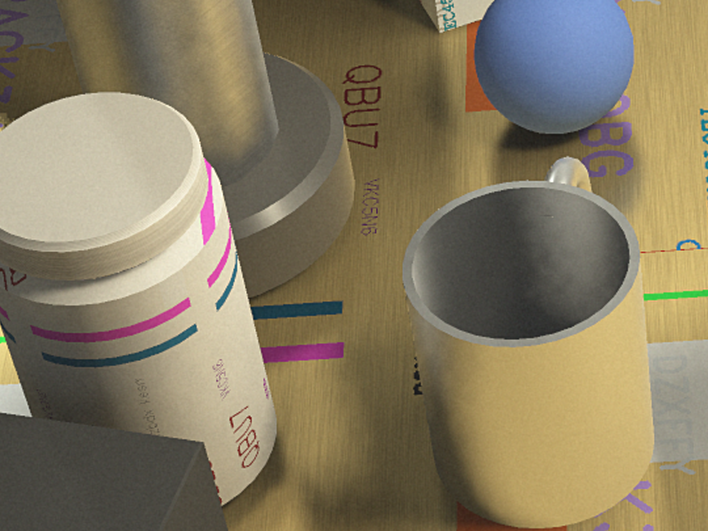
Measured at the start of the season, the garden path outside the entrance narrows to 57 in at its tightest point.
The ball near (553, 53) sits 32 in from the camera.
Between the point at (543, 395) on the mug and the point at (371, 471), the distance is 3 in.
